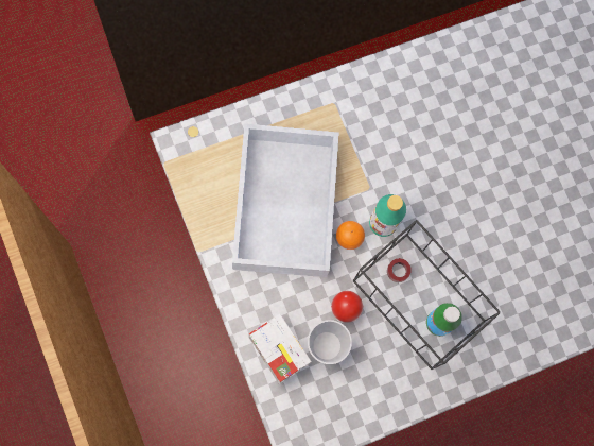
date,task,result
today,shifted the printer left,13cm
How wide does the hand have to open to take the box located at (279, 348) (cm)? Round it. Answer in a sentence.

Width-wise, the box located at (279, 348) comes in at 8cm.

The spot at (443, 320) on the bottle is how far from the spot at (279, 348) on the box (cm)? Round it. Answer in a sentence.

The spot at (279, 348) on the box and the spot at (443, 320) on the bottle are 34cm apart.

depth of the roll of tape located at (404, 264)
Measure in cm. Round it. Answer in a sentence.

The camera is separated from the roll of tape located at (404, 264) by 204cm.

